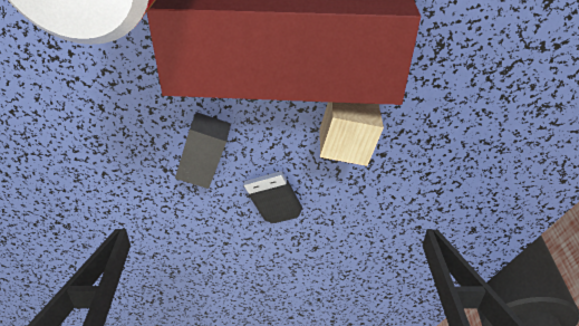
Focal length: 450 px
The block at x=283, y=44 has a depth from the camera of 25 cm.
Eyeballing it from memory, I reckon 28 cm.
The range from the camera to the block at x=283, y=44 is 25 cm.
